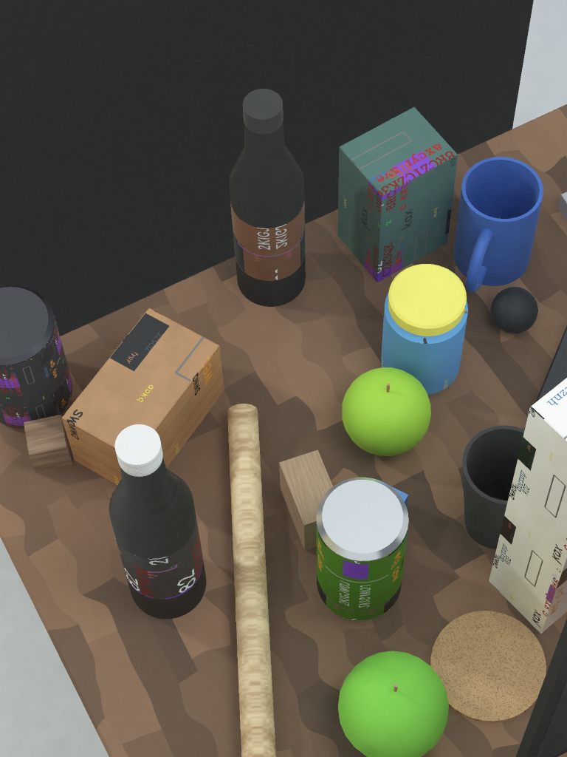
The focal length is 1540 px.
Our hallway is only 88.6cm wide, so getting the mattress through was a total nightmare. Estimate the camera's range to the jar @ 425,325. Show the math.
Actual size ~ 9.6 cm
Endpoints: (415, 378), (432, 265)
Apparent size = sqrt((432 - 415)**2 + (378 - 265)**2) = 114 px
Distance from the camera = focal length * actual size / apparent size = 1540 * 9.6 / 114 = 129.7 cm
